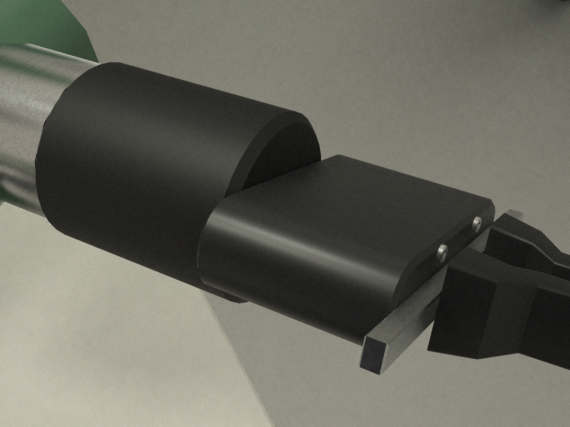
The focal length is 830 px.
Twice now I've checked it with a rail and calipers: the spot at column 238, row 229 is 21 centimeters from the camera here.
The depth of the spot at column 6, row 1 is 29.9 centimeters.
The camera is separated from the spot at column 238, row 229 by 21 centimeters.
